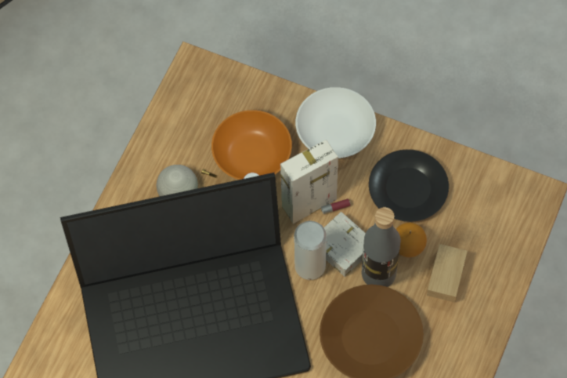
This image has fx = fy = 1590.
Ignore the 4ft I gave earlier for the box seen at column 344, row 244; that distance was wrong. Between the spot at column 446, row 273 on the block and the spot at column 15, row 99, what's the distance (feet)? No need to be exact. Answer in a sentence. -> Between the spot at column 446, row 273 on the block and the spot at column 15, row 99, the distance is 5ft.
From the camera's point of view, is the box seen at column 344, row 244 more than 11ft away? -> No.
